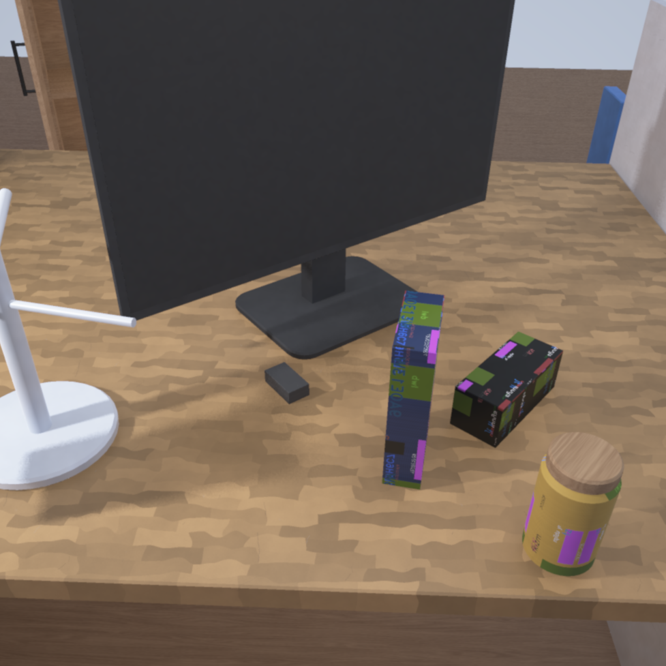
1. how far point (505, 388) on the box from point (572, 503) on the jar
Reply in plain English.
That's roughly 189 mm.
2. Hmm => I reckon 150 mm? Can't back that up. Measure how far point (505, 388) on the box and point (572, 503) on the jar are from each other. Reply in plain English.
My estimate is 189 mm.
